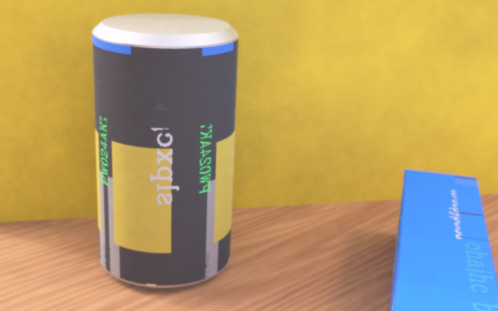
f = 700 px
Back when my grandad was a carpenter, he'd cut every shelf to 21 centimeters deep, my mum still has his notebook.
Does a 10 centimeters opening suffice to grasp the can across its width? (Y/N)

Y

